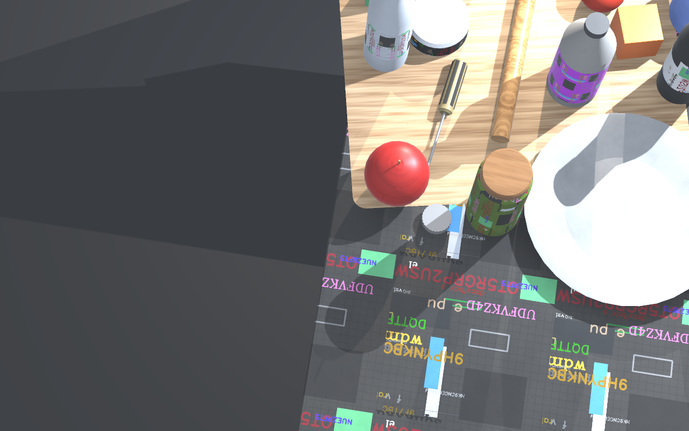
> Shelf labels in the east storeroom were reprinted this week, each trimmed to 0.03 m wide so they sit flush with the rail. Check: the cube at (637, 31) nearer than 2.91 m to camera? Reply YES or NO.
YES
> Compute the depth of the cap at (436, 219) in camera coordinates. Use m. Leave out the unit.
2.21
